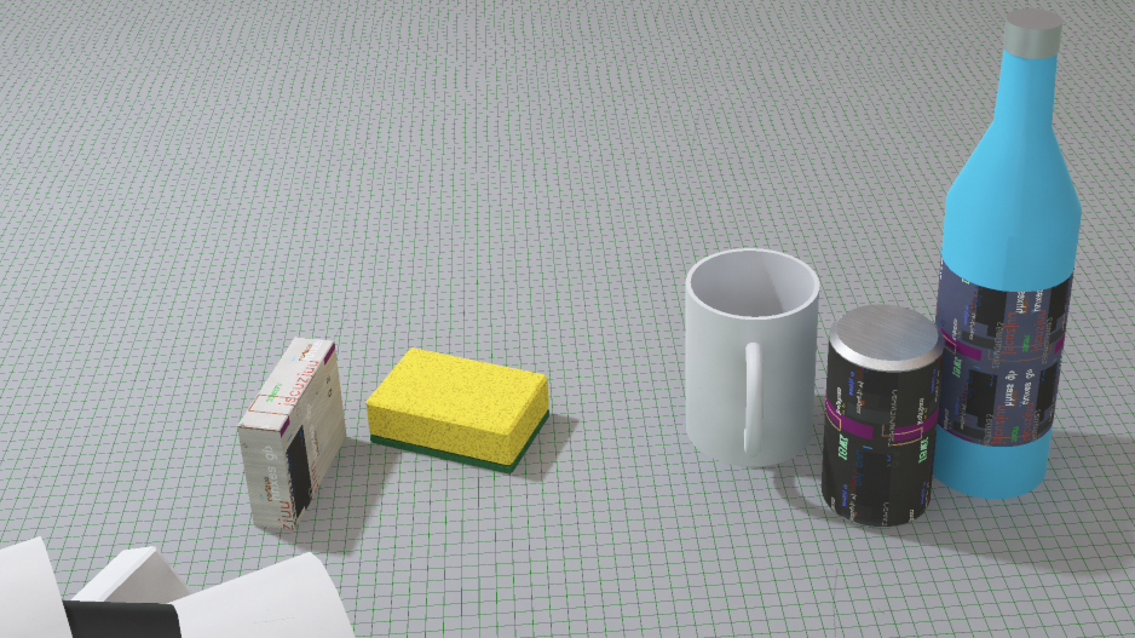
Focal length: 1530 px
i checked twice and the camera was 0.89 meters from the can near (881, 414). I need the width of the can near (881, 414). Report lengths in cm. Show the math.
Depth ~ 89.0 cm (given)
Edges: (825, 412), (936, 420)
Span in the image = sqrt((936 - 825)**2 + (420 - 412)**2) = 111 px
Actual span = depth * span in the image / focal length = 89.0 * 111 / 1530 = 6.5 cm
